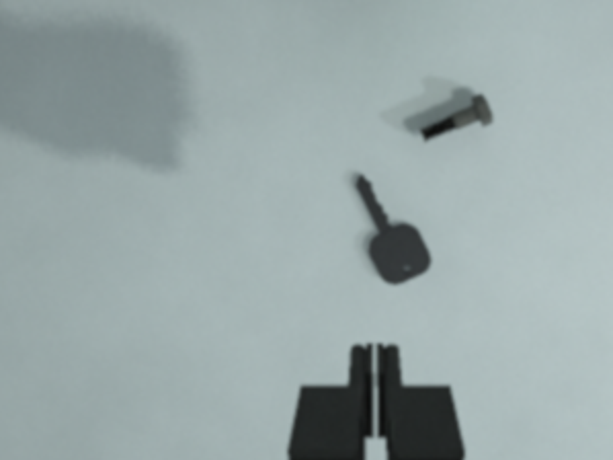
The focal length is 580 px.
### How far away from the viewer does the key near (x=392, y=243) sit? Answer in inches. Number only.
10.8

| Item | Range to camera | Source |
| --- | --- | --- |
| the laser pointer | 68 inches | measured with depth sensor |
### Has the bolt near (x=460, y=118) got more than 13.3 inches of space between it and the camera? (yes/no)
no

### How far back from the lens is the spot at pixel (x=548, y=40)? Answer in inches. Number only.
9.5

